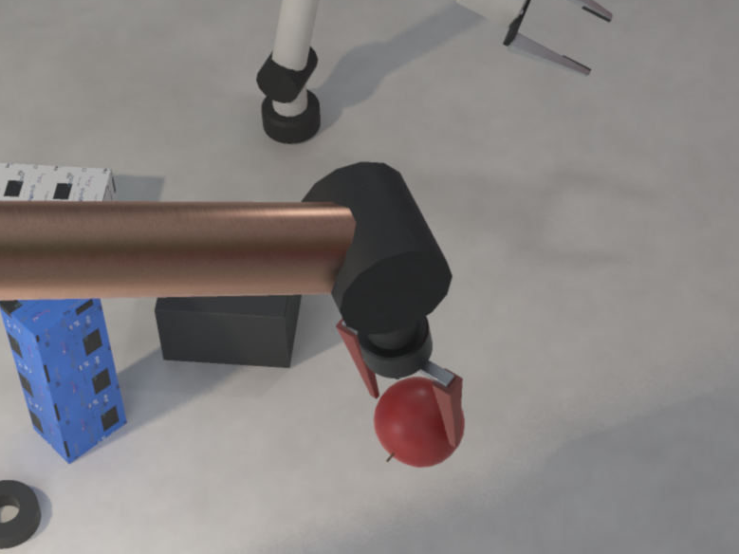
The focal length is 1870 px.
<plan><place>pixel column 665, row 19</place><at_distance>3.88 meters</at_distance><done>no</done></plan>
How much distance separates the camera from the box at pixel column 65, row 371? About 1.81 meters.
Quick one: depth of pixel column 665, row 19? Looks like 2.31 meters.
